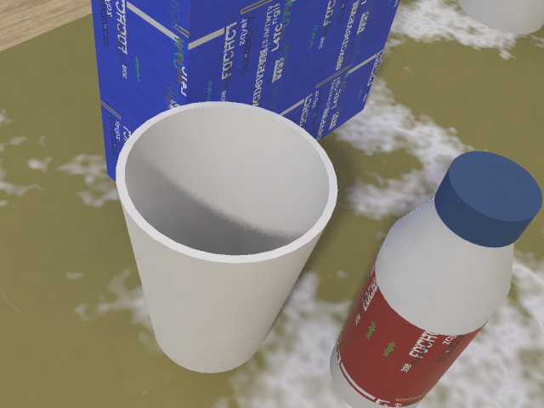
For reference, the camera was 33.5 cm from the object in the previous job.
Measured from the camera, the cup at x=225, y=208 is 27.1 cm away.
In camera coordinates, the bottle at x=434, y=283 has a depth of 19.6 cm.
